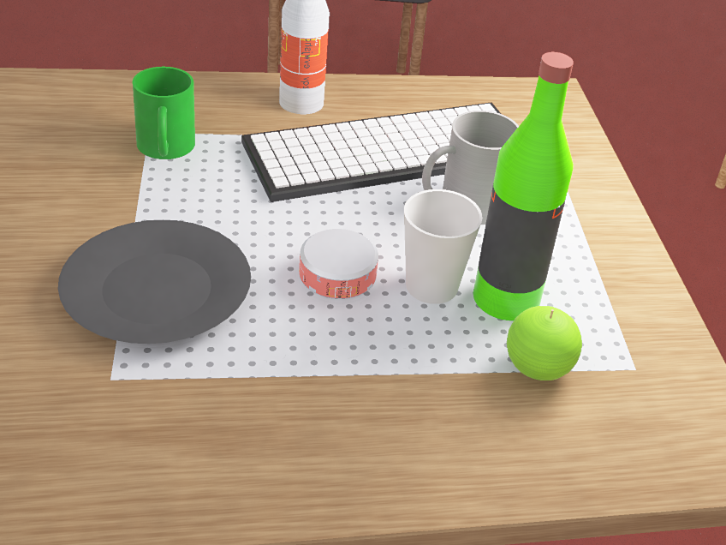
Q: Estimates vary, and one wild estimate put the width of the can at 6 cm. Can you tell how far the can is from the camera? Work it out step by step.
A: Real size: about 8.2 cm
Edge pixels: (300, 263), (377, 263)
Apparent size = 377 - 300 = 77 px
Focal length: about 1030 px
Distance = focal length * real size / apparent size = 1030 * 8.2 / 77 = 109.7 cm
